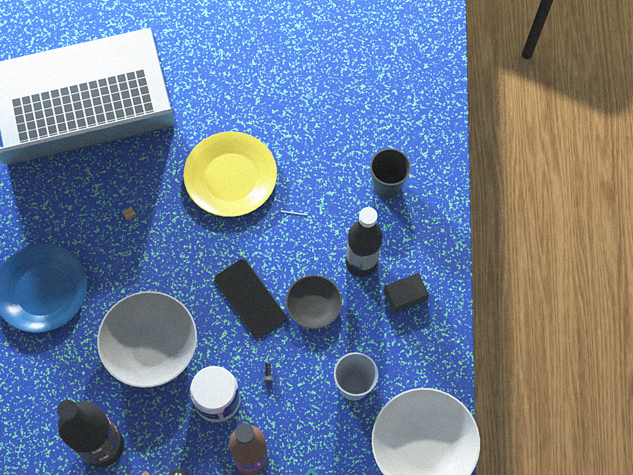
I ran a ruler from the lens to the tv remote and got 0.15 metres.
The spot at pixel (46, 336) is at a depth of 2 metres.
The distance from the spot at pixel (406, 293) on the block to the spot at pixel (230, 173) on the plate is 0.4 metres.
